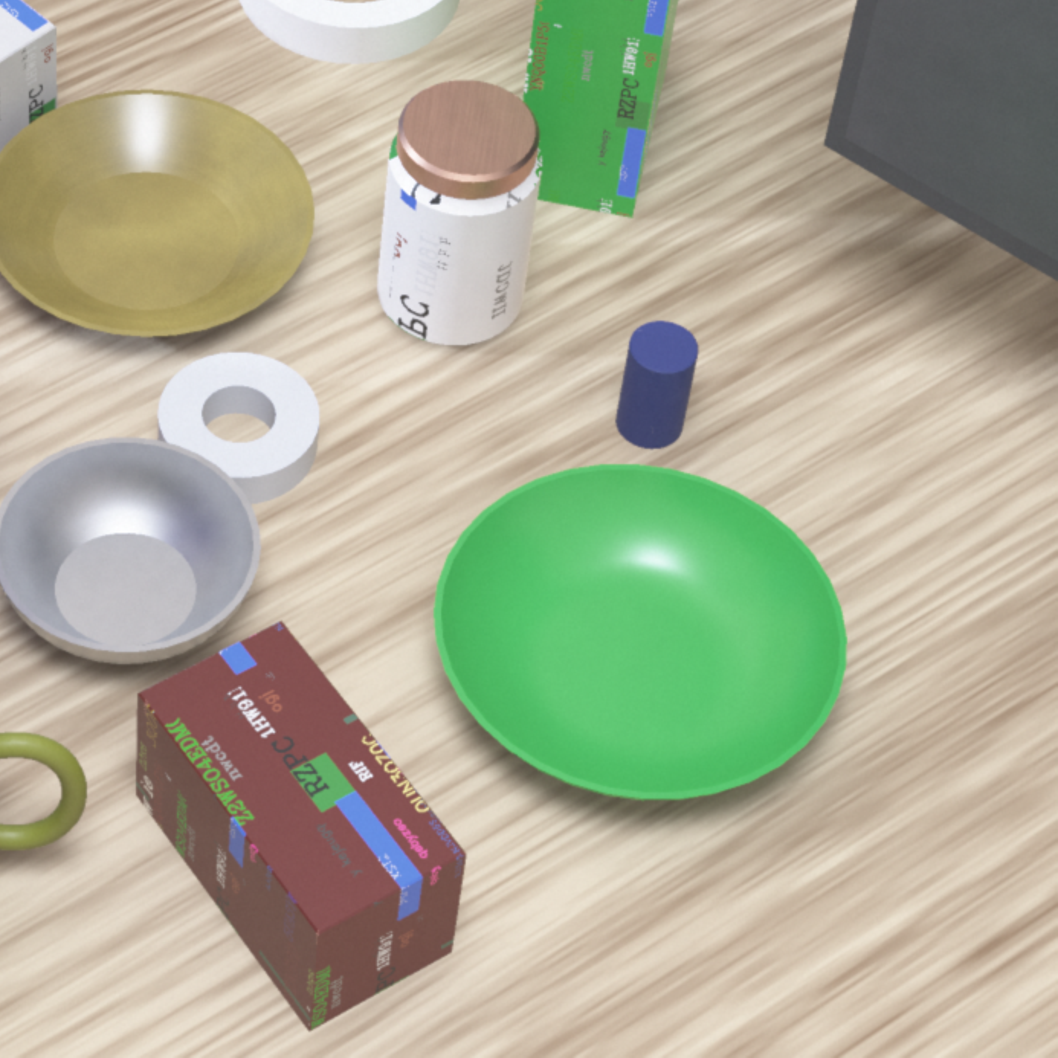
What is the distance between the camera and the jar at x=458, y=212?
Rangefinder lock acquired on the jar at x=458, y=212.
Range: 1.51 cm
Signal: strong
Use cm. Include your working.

1.51 cm can't be right, so I'll go by the picture.
Real size ≈ 12.0 cm
Edge pixels: (447, 344), (473, 81)
Size in pixels = √((473 - 447)² + (344 - 81)²) = 264 px
Focal length ≈ 3490 px
Depth = focal length · real size / size in pixels = 3490 · 12.0 / 264 = 158.6 cm
